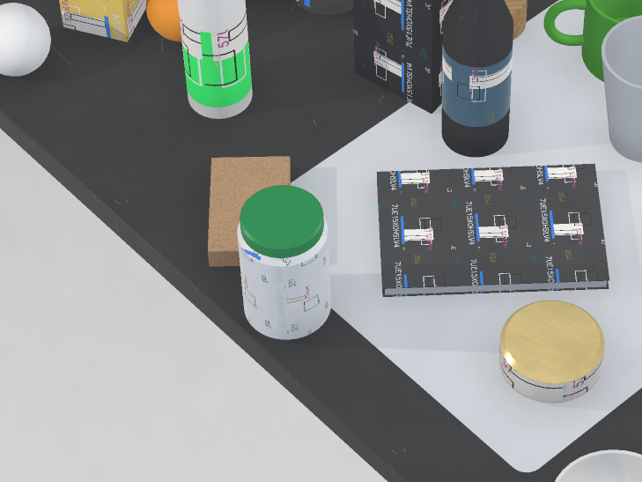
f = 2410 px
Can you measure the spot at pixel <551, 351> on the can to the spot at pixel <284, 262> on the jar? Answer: 0.2 m.
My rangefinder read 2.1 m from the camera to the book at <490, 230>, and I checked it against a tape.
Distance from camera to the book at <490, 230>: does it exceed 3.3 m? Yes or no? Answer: No.
